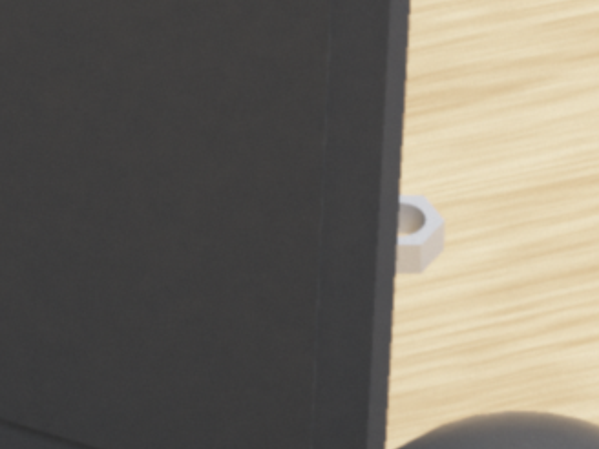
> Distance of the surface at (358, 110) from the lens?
70.7 cm
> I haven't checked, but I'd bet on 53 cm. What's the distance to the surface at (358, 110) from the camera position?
70.7 cm
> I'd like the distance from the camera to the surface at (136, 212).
73.4 cm
